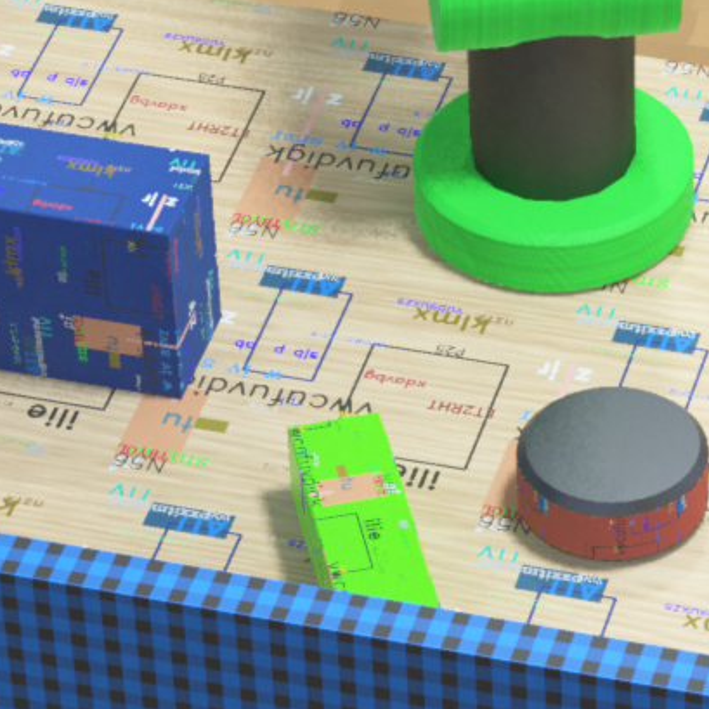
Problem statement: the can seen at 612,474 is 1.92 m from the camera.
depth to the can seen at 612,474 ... 1.92 m
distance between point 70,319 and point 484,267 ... 0.17 m
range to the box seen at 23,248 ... 1.98 m
